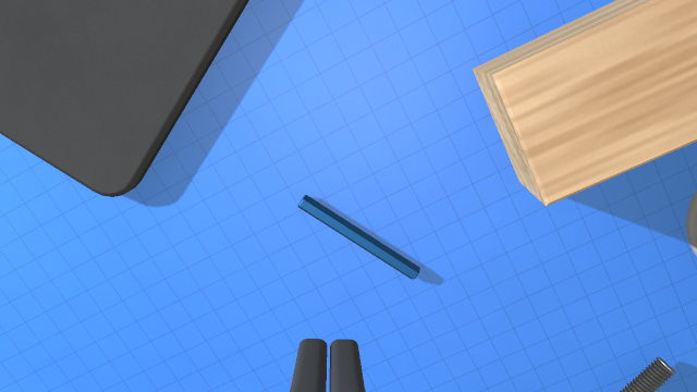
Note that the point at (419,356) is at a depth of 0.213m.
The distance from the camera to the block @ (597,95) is 0.154m.
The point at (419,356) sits 0.213m from the camera.
